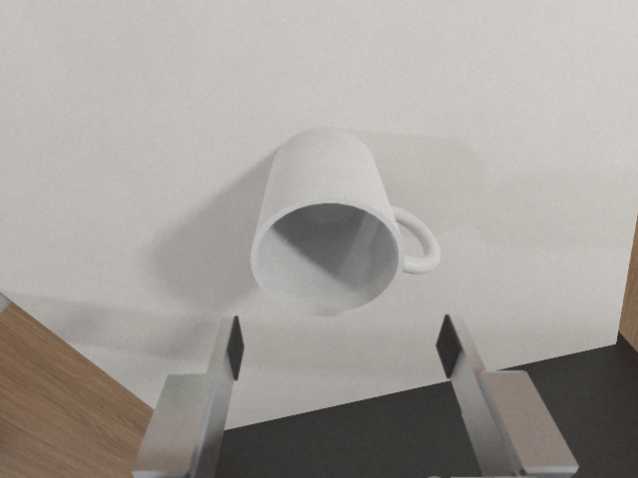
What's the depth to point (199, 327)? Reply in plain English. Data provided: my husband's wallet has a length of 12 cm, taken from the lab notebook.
Point (199, 327) sits about 34.8 cm away.
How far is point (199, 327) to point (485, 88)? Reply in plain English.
31.9 cm or so.
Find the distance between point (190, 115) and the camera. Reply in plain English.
Its depth is about 22.6 cm.
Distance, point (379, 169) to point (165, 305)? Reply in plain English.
About 23.5 cm, straight-line.
